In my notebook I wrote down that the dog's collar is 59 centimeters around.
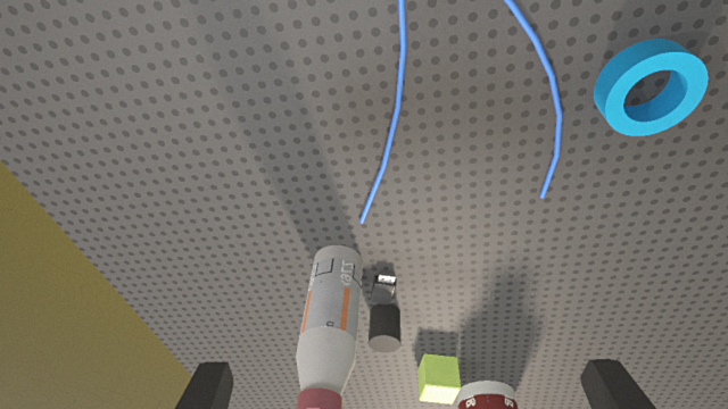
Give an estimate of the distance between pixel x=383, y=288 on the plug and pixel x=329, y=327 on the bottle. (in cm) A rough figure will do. Roughly 9 centimeters in a straight line.
